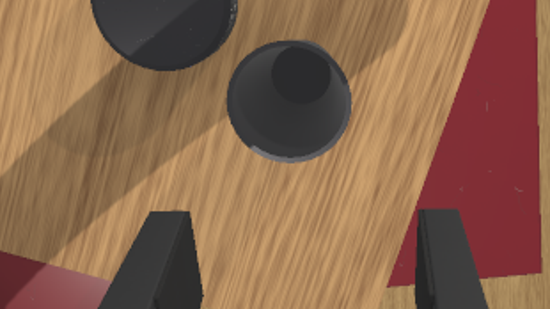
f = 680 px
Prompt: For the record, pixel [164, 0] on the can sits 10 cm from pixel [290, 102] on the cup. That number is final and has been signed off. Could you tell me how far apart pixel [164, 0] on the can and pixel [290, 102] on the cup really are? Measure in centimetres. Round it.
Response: 10 cm

